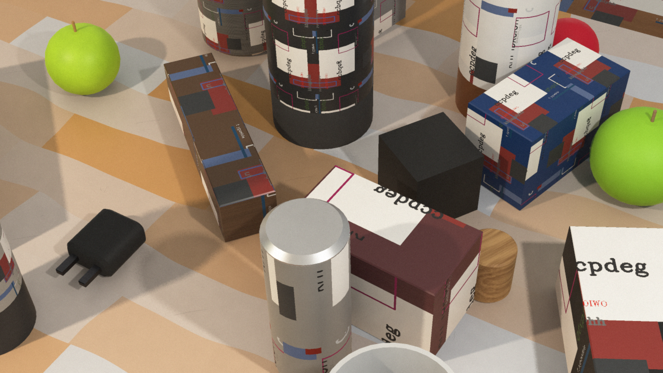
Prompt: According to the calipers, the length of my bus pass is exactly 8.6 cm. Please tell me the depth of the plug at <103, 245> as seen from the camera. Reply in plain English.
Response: It's roughly 67.2 cm from the lens.

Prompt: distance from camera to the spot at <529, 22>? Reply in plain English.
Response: Approximately 70.9 cm.

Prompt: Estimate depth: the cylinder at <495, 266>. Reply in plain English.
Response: About 62.5 cm.

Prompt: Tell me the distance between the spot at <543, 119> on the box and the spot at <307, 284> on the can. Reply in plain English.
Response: It's about 25.5 cm.

